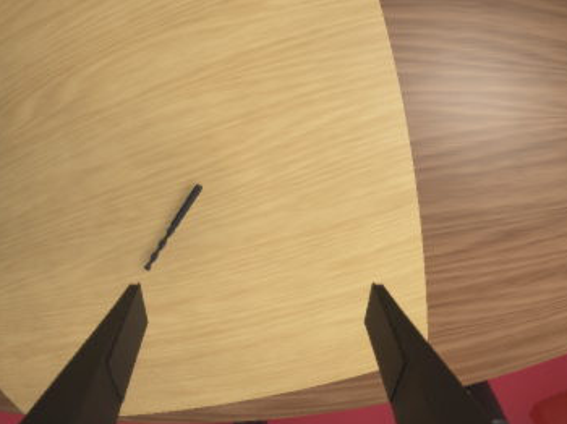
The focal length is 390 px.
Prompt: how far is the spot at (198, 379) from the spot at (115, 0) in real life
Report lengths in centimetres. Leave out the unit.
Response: 24.8

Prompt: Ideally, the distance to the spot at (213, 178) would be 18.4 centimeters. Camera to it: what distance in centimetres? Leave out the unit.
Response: 19.3

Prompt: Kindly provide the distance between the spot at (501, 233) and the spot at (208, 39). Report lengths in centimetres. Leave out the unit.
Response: 20.5

